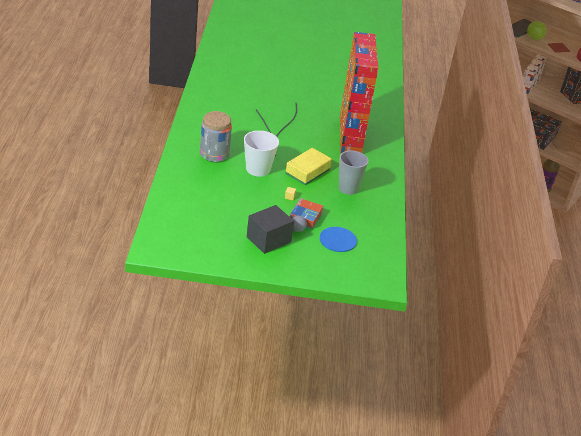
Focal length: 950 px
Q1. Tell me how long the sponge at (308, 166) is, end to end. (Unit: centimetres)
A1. 11 centimetres

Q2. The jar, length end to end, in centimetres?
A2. 13 centimetres

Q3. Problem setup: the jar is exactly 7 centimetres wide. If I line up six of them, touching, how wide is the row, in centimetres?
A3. 42 centimetres

